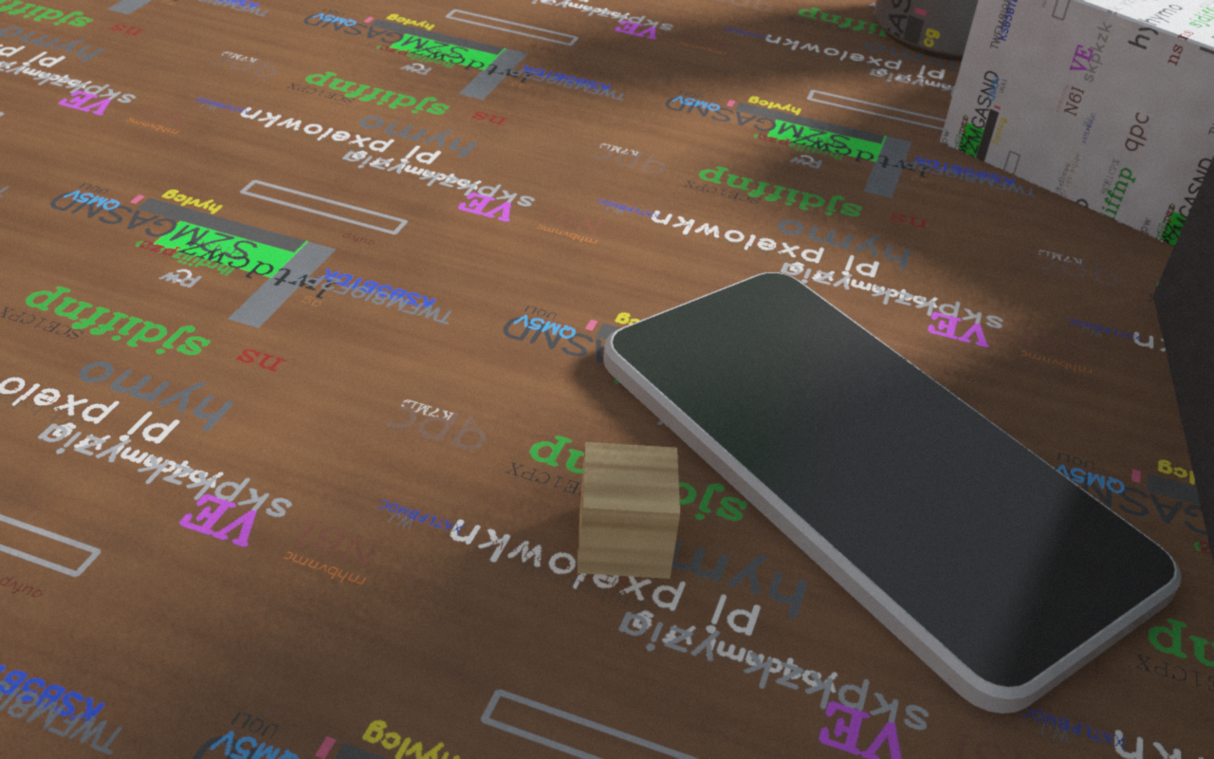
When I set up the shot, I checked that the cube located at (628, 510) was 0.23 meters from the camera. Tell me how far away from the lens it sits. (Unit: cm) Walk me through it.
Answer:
Distance from the camera ≈ 23.0 cm (given)
There's nothing to calculate: the depth is 23.0 cm.
